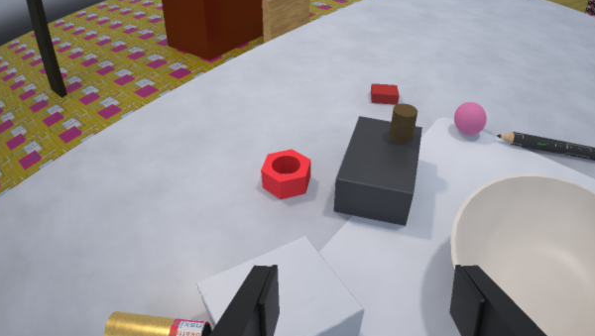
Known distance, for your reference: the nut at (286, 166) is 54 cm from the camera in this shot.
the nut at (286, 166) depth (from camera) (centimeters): 54
